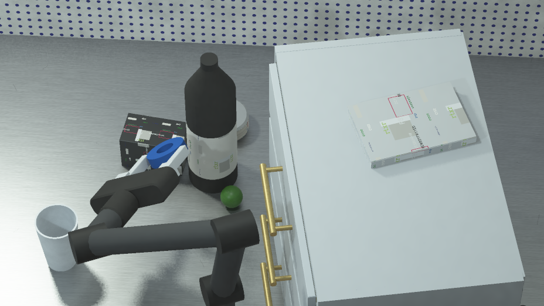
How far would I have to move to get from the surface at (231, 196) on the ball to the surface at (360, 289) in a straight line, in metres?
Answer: around 0.63 meters
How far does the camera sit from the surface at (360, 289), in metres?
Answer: around 2.7 meters
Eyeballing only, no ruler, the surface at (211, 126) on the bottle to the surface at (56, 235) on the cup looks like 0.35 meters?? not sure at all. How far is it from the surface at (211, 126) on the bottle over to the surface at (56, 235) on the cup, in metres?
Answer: around 0.33 meters
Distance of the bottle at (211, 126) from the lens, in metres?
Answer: around 3.19 meters
